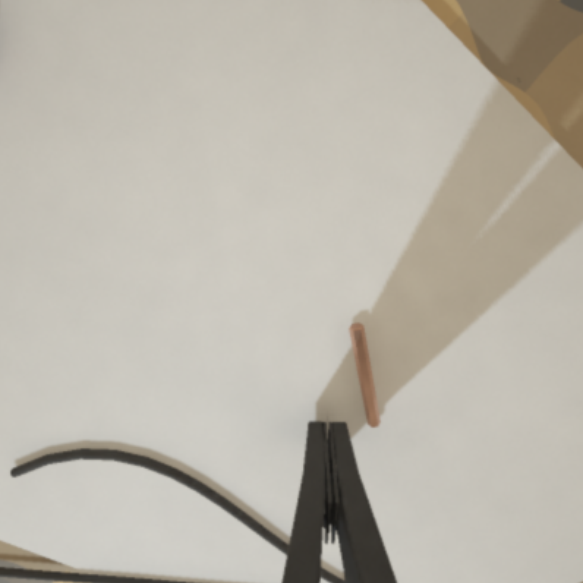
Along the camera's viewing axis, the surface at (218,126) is 106 mm out.
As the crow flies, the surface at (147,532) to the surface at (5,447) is 76 mm.
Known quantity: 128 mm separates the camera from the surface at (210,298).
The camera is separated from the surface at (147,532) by 186 mm.
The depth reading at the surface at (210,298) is 128 mm.
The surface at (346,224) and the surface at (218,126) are 44 mm apart.
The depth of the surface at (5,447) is 163 mm.
